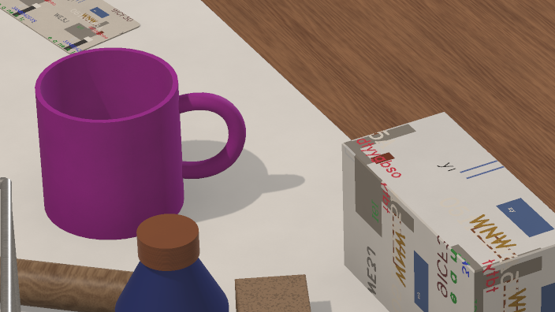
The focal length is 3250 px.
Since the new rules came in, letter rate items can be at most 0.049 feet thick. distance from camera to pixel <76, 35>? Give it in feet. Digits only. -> 6.6
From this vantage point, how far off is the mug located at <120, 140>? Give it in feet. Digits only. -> 5.9
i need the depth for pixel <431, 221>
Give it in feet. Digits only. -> 5.5
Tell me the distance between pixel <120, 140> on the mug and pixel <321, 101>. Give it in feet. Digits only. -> 4.8
